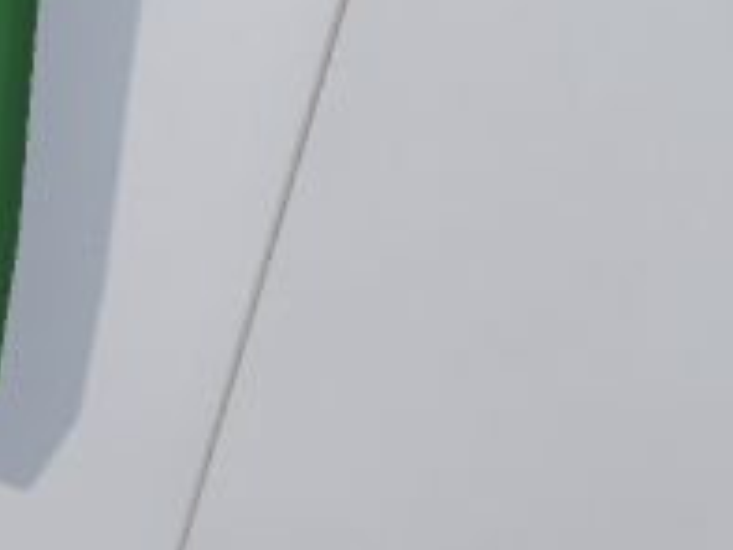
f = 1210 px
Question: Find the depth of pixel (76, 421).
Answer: 8.7 cm

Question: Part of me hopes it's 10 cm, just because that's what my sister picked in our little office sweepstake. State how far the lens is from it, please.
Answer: 8.7 cm

